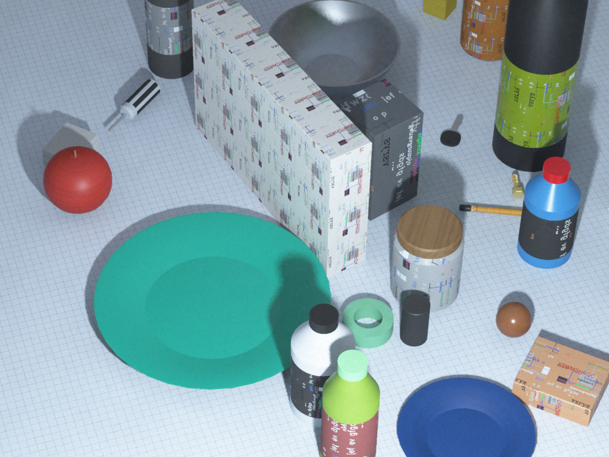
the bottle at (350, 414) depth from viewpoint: 6.1 ft
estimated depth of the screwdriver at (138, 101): 7.6 ft
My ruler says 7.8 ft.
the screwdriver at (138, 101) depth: 7.8 ft
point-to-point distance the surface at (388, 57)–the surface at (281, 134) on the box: 1.1 ft
